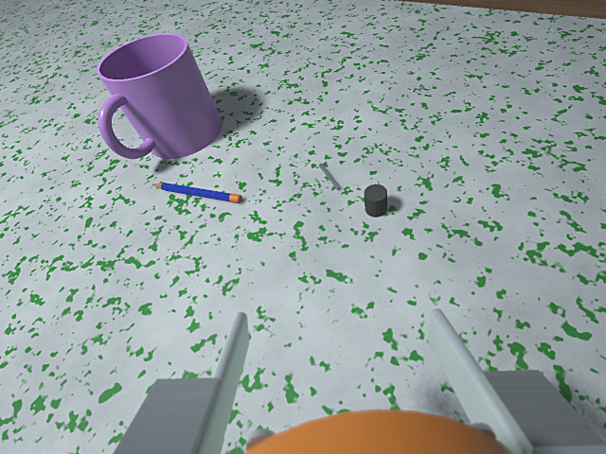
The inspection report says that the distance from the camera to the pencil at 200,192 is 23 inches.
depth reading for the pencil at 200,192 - 23 inches
